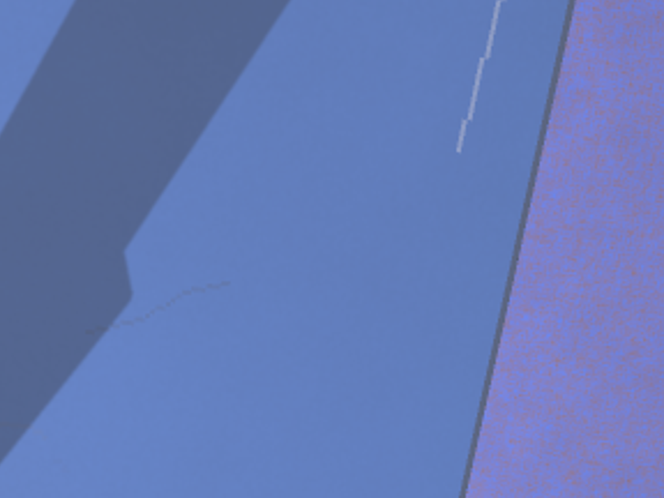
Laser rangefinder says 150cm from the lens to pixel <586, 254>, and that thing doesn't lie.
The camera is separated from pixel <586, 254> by 150cm.
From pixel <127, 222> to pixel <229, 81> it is 2.8cm.
